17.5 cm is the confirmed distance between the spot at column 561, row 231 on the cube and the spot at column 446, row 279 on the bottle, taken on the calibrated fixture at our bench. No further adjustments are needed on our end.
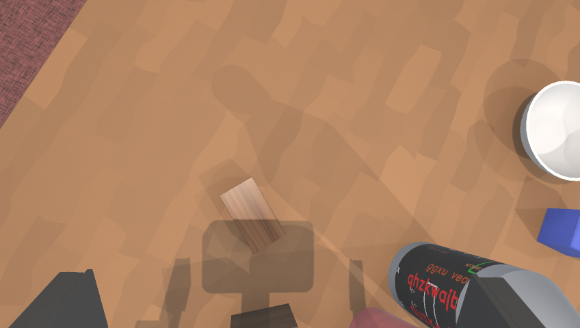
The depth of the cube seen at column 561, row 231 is 32 cm.
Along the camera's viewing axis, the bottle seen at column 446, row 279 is 23.6 cm out.
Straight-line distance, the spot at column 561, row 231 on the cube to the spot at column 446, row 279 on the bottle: 17.5 cm.
